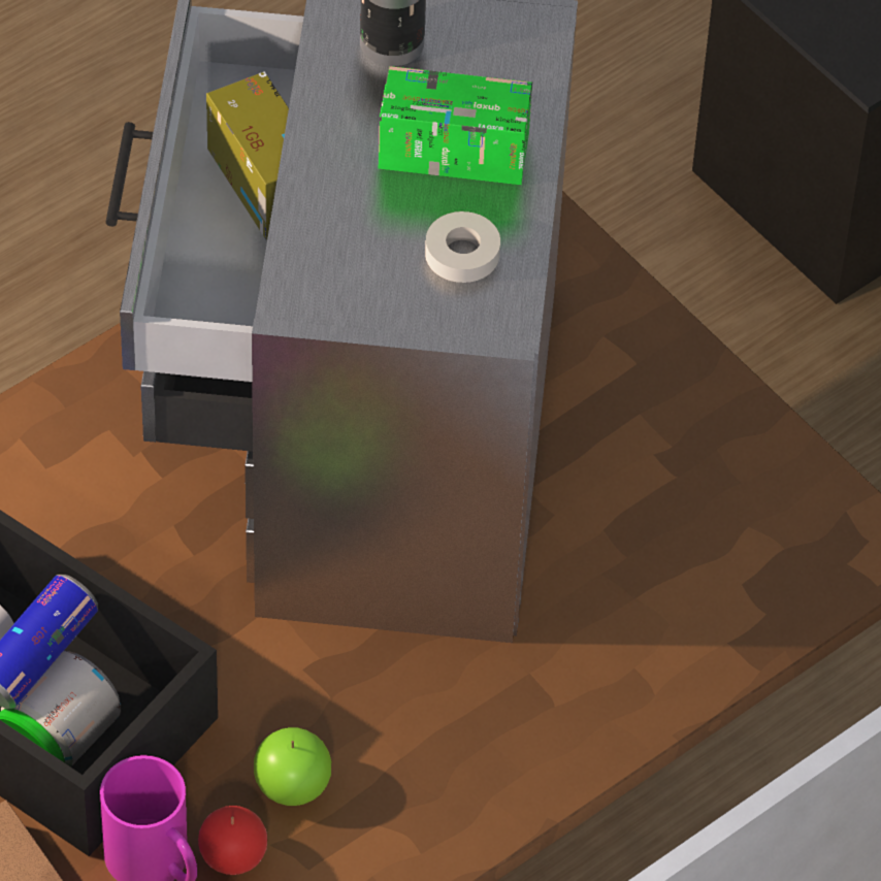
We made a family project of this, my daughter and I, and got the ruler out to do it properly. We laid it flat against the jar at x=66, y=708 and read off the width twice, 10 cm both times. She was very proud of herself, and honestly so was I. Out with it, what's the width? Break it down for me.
Actual span ≈ 10.0 cm (as stated)
Answer: 10.0 cm
